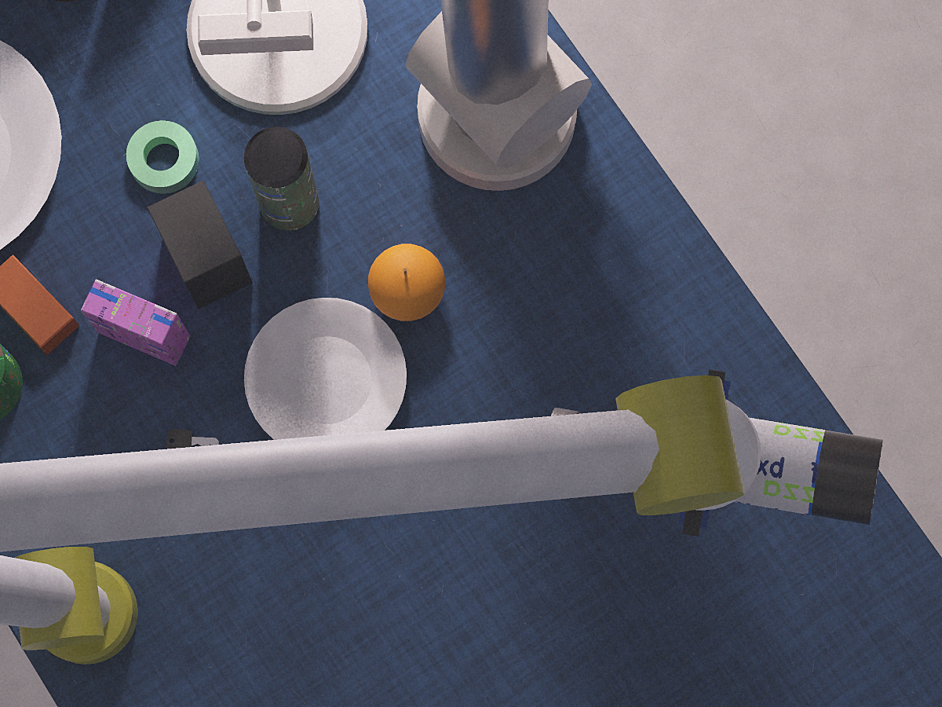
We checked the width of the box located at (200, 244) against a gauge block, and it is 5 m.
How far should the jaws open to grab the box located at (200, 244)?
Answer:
I think there's been a mix-up: it looks like 5 centimeters, not 5 m.
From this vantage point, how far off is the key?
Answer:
171 centimeters
